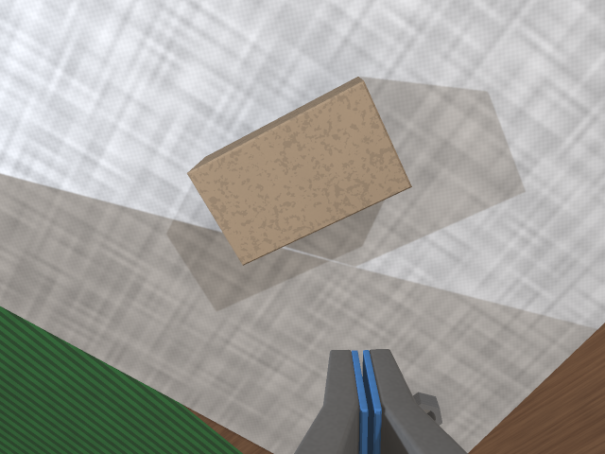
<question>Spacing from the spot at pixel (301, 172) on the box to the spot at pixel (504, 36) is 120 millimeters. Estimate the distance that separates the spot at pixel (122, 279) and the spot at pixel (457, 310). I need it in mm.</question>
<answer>201 mm</answer>
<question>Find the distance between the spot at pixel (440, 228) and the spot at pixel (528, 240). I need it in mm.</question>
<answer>50 mm</answer>
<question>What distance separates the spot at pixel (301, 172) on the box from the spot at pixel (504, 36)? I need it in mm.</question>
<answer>120 mm</answer>
